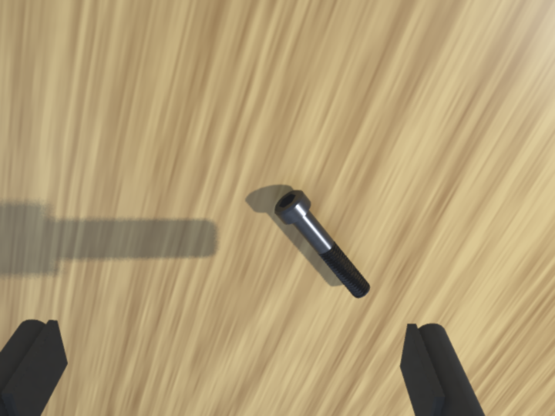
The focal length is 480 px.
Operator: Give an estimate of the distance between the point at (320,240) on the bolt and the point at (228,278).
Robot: 4.2 centimeters
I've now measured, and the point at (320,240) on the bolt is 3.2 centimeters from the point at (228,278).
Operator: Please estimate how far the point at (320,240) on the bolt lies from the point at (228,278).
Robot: 3.2 centimeters
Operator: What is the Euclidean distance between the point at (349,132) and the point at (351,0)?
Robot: 3.1 centimeters
